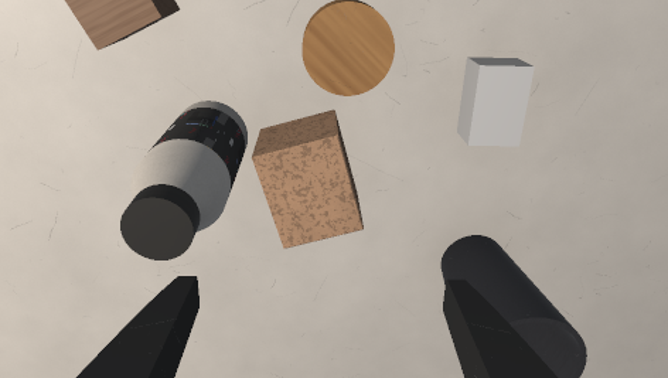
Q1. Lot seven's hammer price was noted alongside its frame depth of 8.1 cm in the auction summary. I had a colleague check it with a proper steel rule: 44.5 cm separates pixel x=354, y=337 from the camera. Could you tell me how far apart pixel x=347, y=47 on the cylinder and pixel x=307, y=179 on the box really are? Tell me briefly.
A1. Straight line: 8.8 cm.

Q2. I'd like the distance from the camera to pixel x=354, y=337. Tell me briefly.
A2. The camera is 44.5 cm from pixel x=354, y=337.

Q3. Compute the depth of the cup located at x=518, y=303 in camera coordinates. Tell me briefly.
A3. Depth: 31 cm.

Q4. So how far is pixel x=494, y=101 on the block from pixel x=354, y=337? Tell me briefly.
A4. 24.2 cm

